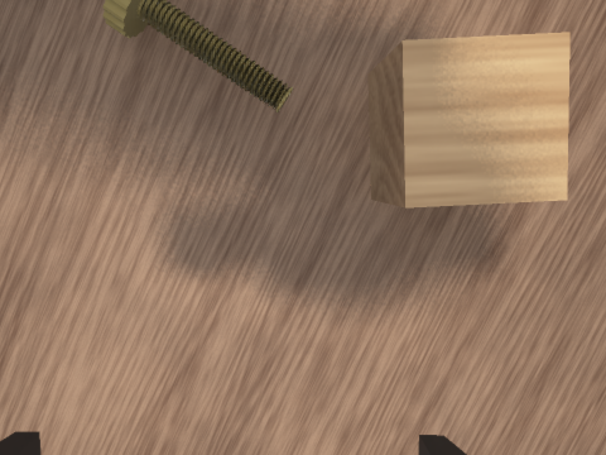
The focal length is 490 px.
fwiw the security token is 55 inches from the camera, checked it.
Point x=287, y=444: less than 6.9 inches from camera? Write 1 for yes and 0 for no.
0
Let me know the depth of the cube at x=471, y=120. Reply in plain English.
In camera coordinates, the cube at x=471, y=120 has a depth of 6.2 inches.
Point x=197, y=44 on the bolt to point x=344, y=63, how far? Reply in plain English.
The distance from point x=197, y=44 on the bolt to point x=344, y=63 is 2.4 inches.
